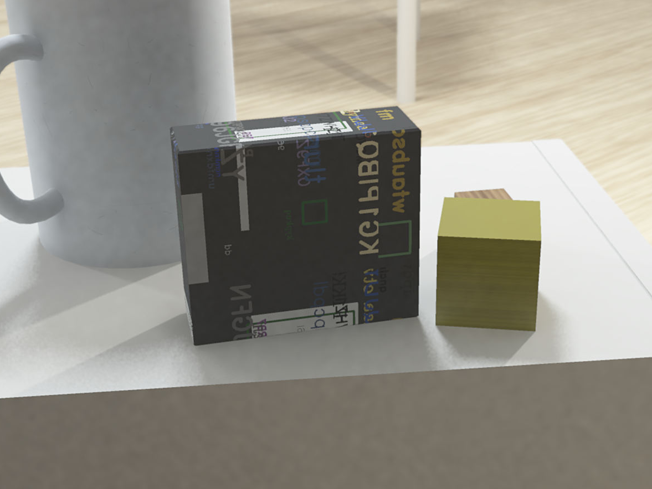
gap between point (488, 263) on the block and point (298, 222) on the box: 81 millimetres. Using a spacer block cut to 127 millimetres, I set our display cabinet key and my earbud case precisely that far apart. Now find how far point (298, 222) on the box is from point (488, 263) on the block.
81 millimetres
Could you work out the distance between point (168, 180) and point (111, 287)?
57 millimetres
